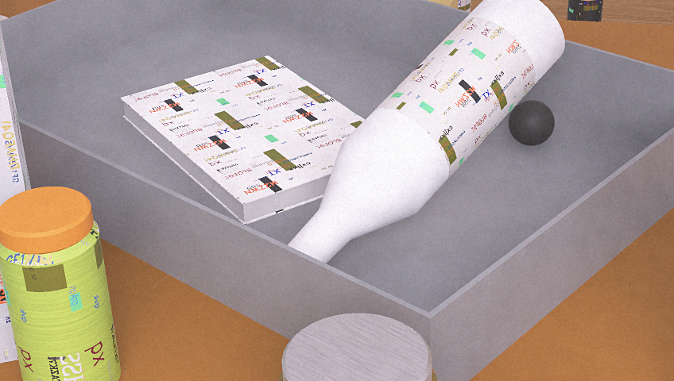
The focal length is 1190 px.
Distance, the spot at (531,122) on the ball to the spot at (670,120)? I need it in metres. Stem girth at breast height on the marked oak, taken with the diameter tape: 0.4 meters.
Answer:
0.118
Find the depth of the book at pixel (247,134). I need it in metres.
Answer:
1.029
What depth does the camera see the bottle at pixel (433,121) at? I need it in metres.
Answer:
0.869
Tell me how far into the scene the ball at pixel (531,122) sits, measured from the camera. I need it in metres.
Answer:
1.013
